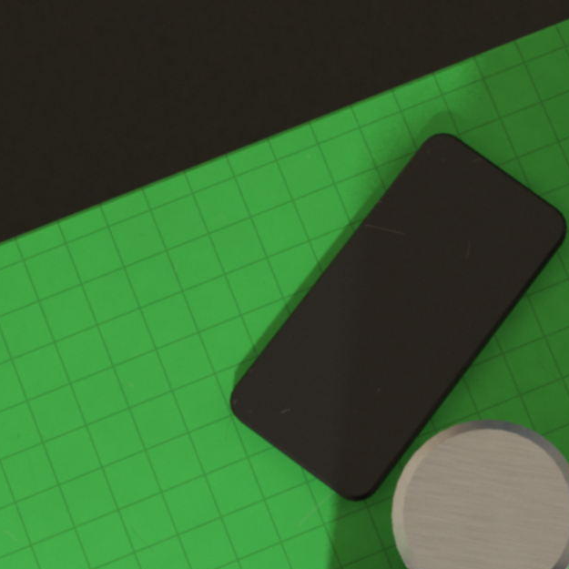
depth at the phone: 0.719 meters
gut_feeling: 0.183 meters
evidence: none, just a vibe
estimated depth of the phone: 0.719 meters
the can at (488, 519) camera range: 0.592 meters
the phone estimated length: 0.15 meters
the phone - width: 0.073 meters
